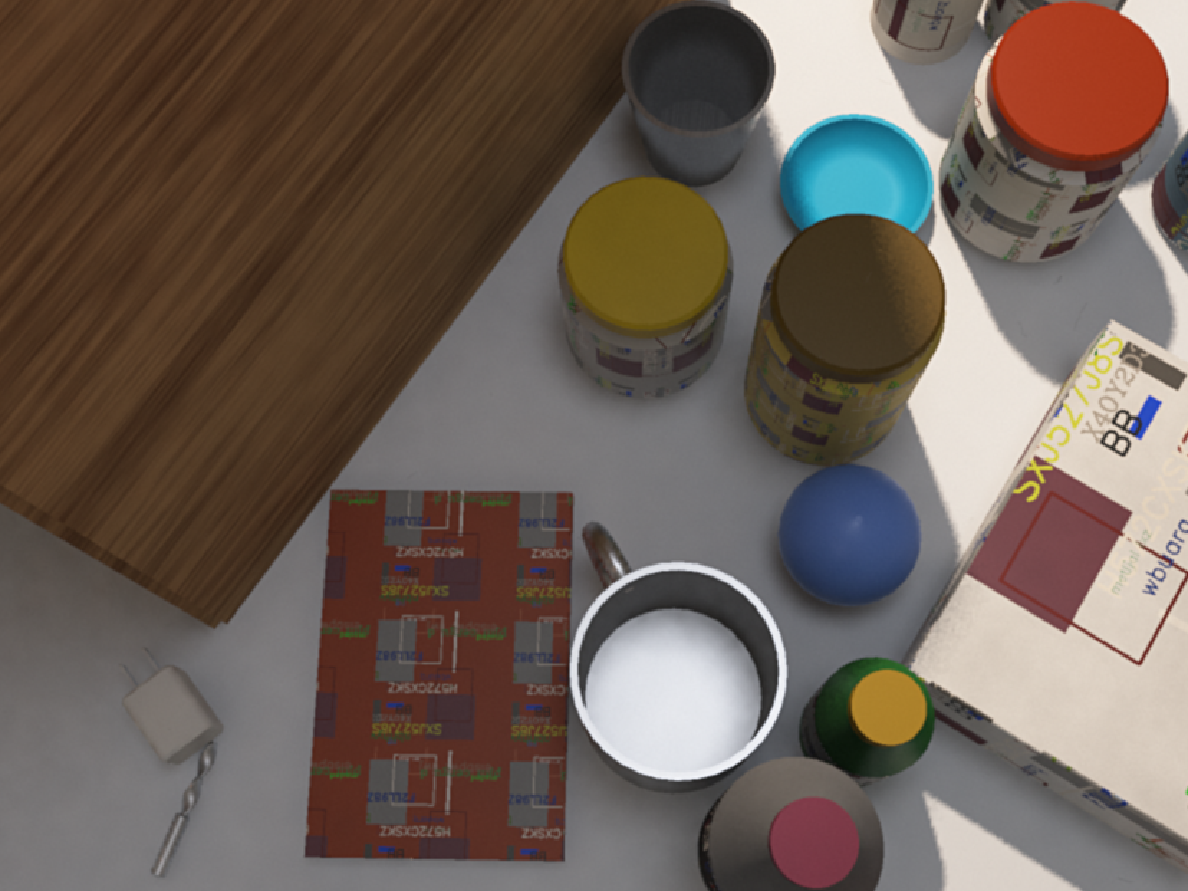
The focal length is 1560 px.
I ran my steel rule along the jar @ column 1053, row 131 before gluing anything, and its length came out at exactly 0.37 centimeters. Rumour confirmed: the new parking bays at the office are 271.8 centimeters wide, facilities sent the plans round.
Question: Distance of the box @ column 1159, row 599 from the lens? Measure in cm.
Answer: I'd estimate 69.5 centimeters.

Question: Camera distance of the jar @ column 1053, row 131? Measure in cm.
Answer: Its depth is about 69.8 centimeters.

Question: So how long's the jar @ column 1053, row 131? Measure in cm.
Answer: It looks closer to 13.3 centimeters, so I'd double-check that 0.37 centimeters.

